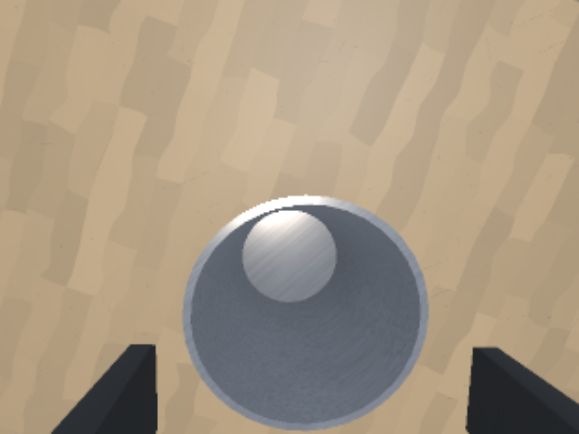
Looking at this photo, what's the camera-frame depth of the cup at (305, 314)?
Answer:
~231 mm
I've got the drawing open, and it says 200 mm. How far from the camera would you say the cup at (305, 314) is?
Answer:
200 mm
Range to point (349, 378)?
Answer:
~147 mm
